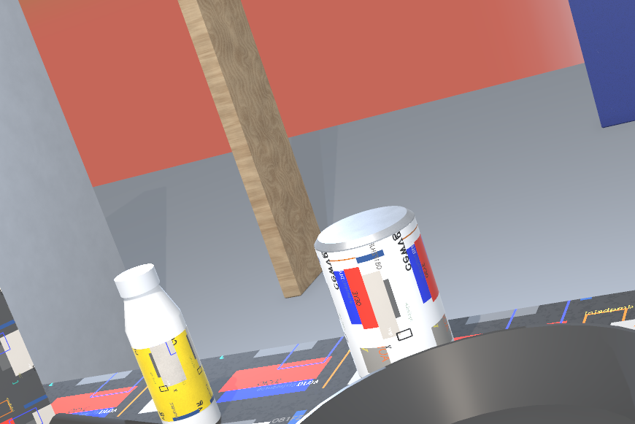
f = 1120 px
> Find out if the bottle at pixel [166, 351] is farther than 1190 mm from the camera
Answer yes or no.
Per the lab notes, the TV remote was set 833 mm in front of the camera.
no
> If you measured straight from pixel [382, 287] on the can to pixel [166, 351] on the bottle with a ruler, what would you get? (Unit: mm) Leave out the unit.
164
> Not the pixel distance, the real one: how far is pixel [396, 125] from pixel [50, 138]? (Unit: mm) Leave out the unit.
2534
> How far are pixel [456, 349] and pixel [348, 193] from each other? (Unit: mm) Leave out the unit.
3410
